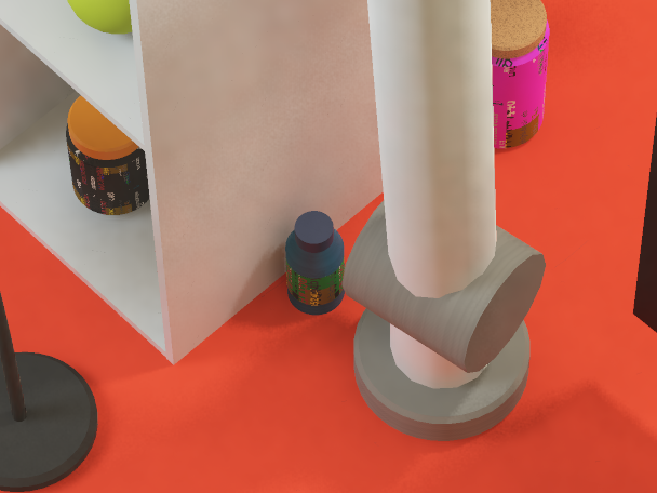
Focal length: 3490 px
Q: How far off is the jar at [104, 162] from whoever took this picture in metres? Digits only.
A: 2.71
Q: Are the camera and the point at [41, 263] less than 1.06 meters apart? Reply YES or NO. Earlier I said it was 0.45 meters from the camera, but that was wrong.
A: NO
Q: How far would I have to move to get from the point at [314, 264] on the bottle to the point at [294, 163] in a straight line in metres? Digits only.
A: 0.09
